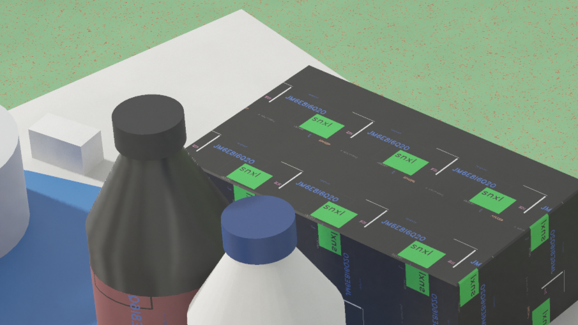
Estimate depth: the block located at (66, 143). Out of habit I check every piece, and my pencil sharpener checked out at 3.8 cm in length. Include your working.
Real size ≈ 4.0 cm
Endpoints: (28, 131), (104, 156)
Size in the image = √((104 - 28)² + (156 - 131)²) = 80 px
Focal length ≈ 3040 px
Depth = focal length × real size / size in the image = 3040 × 4.0 / 80 = 152.0 cm
